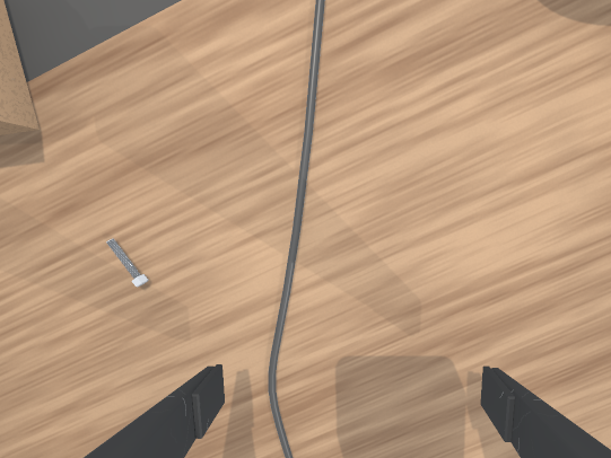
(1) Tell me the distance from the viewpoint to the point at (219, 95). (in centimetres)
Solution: 12.5 cm
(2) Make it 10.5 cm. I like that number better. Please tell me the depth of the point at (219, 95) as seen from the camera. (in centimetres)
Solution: 12.5 cm
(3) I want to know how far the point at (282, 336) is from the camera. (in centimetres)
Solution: 13.1 cm
